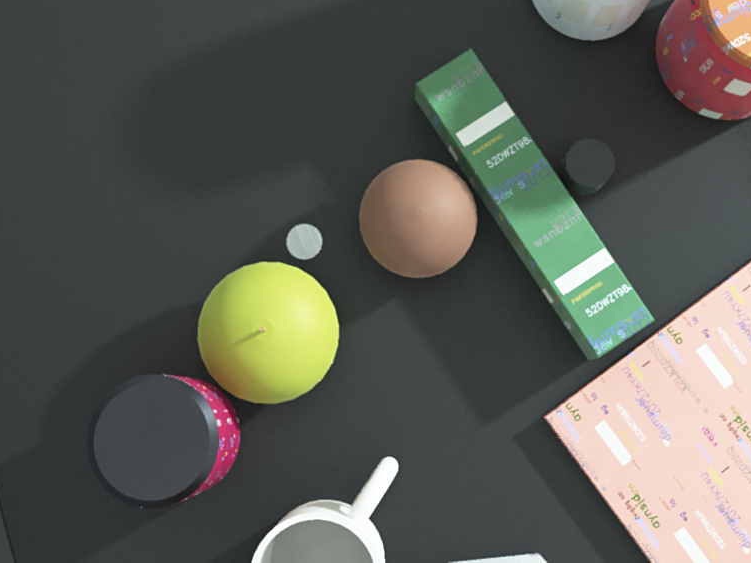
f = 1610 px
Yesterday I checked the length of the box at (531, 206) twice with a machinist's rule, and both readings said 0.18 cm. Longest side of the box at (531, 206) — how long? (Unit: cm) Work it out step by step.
0.18 cm can't be right, so I'll go by the picture.
Depth ≈ 89.9 cm
Edge pixels: (440, 68), (622, 341)
Size in pixels = √((622 − 440)² + (341 − 68)²) = 328 px
Physical size = depth × size in pixels ÷ focal length = 89.9 × 328 ÷ 1610 = 18.3 cm
